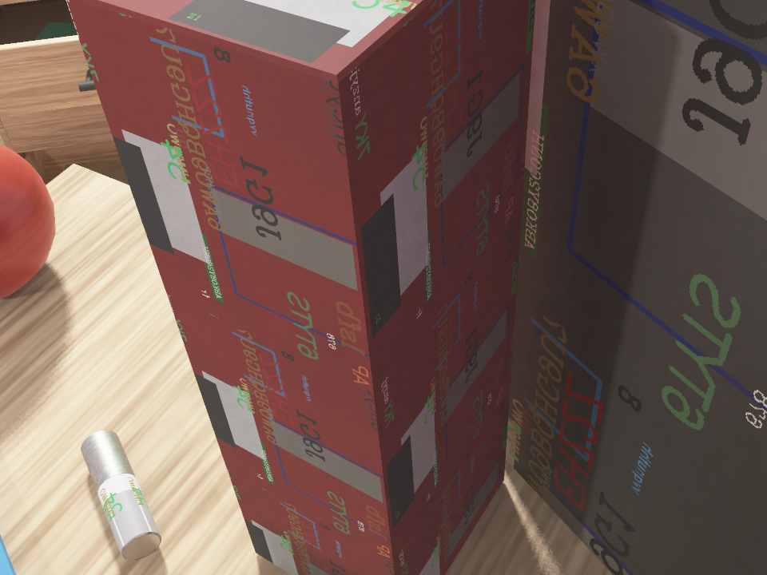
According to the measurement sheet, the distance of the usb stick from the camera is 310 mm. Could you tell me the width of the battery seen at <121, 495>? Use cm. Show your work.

Distance ≈ 31.8 cm
Opposite edges: (101, 502), (139, 487)
Apparent size = √((139 − 101)² + (502 − 487)²) = 41 px
Focal length ≈ 890 px
Real size = distance × apparent size ÷ focal length = 31.8 × 41 ÷ 890 = 1.5 cm
